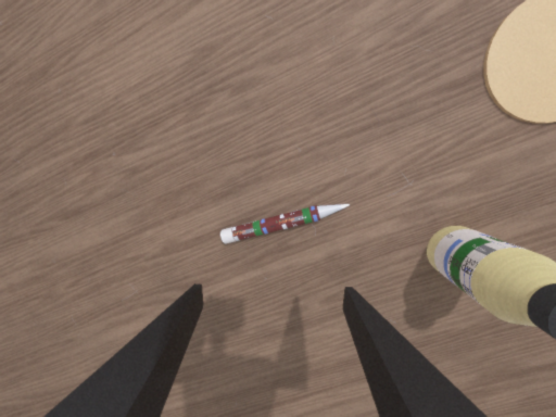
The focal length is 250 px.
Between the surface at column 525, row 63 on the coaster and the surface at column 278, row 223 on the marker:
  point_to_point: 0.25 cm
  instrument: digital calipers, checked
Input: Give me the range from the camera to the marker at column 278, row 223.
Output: 0.244 m
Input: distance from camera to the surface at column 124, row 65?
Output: 0.255 m
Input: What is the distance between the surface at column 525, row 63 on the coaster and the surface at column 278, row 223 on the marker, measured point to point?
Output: 0.25 cm can't be right. It looks like about 0.25 m.
